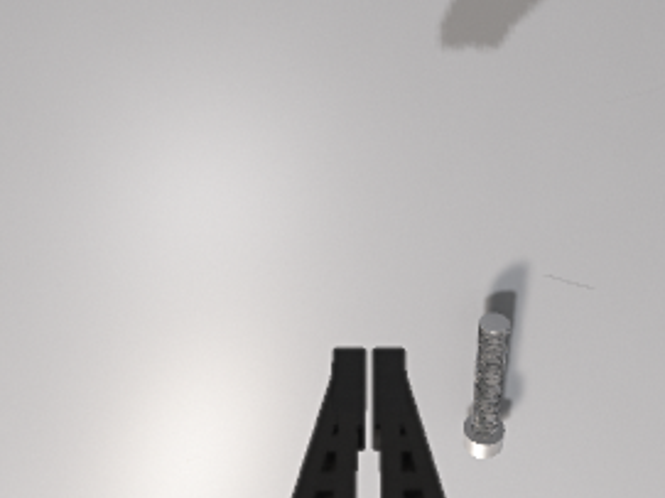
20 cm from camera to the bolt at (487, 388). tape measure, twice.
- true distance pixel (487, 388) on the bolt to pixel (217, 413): 10 cm
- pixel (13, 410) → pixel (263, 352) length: 10 cm
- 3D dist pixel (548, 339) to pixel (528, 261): 4 cm
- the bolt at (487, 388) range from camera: 20 cm
